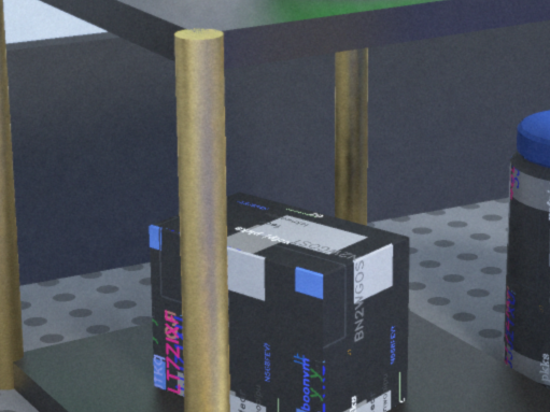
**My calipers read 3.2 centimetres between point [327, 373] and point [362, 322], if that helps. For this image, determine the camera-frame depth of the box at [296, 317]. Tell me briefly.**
Depth: 83.4 centimetres.

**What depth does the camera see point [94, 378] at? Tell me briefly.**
Depth: 92.5 centimetres.

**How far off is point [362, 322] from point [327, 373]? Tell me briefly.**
Based on your figure, 3.2 centimetres.

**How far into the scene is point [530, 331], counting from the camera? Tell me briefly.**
93.2 centimetres.

